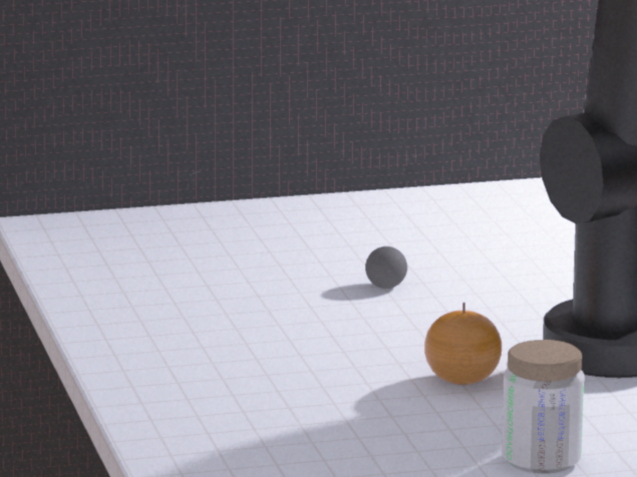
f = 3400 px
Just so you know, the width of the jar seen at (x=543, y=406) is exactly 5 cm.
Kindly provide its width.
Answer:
5 cm.
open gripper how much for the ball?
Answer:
3 cm.
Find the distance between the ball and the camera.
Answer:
249 cm.
